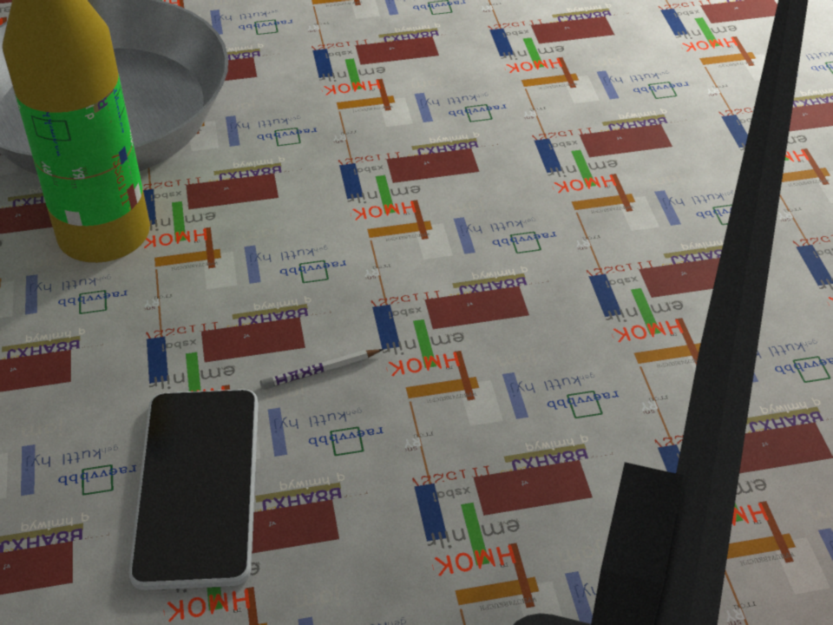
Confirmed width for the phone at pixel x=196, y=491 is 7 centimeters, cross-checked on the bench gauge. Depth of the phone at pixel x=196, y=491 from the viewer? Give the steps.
Real size ≈ 7.0 cm (as stated)
Edges: (139, 487), (253, 492)
Apparent size = √((253 - 139)² + (492 - 487)²) = 114 px
Focal length ≈ 1290 px
Distance from the camera = focal length · real size / apparent size = 1290 · 7.0 / 114 = 79.2 cm
